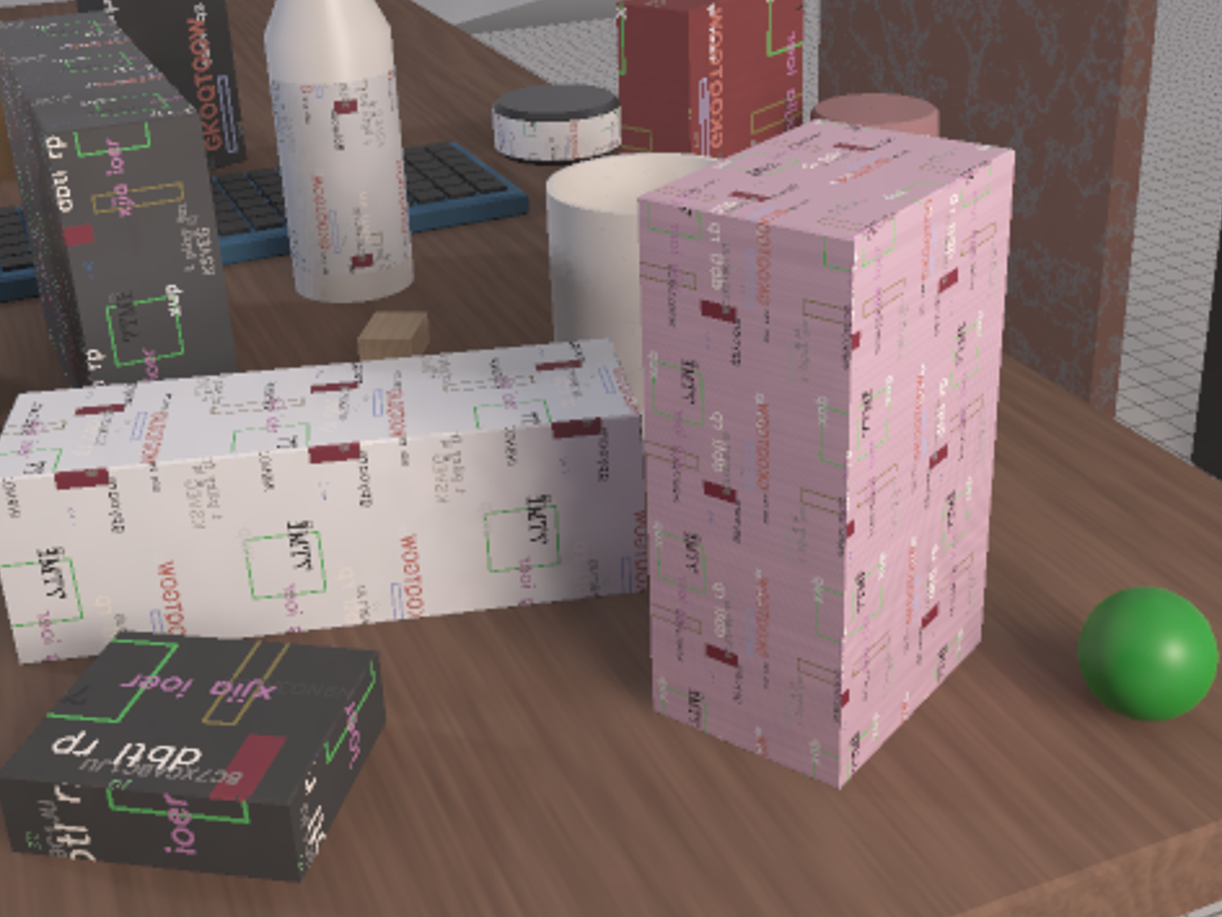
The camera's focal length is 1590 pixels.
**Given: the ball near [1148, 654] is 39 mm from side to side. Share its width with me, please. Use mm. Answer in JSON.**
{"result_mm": 39}

